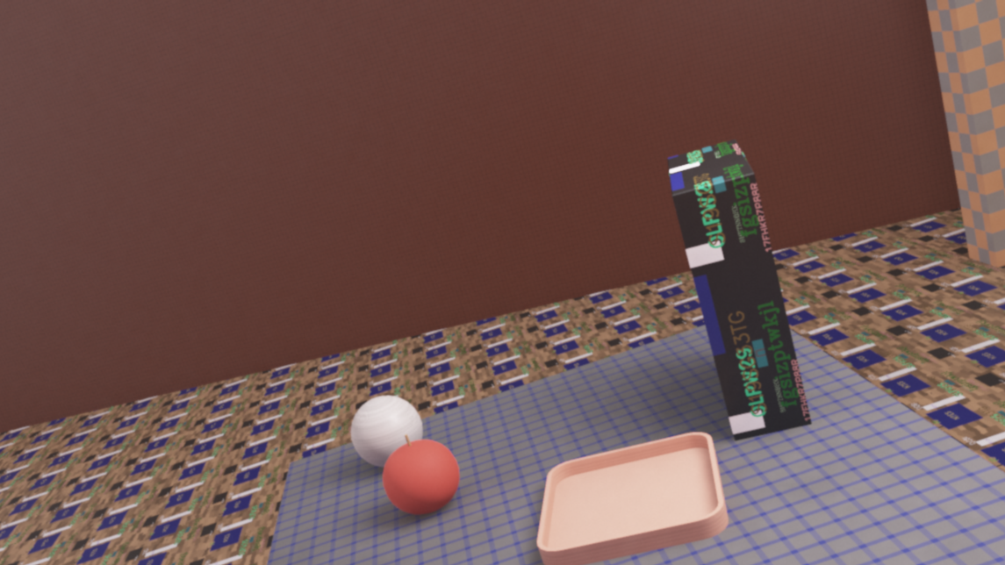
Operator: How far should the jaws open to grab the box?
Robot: Approximately 5.9 centimetres.
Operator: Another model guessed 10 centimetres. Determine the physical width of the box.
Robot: Approximately 5.9 centimetres.
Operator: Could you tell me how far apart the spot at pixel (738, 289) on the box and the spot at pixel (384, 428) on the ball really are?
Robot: Approximately 34.9 centimetres.
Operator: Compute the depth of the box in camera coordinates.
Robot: Approximately 76 centimetres.
